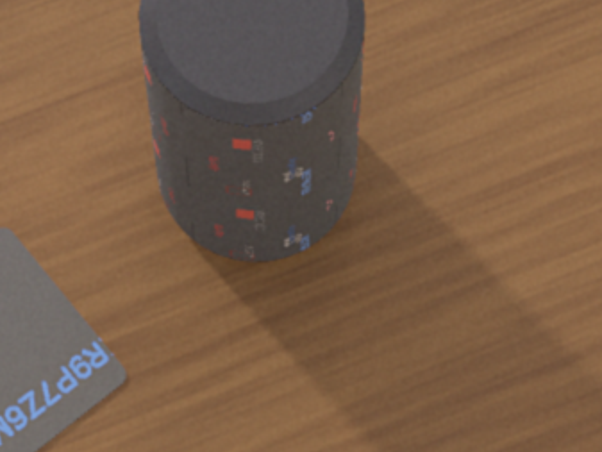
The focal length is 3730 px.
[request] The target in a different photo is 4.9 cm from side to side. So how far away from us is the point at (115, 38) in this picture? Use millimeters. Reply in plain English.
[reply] The point at (115, 38) is at a depth of 1008mm.
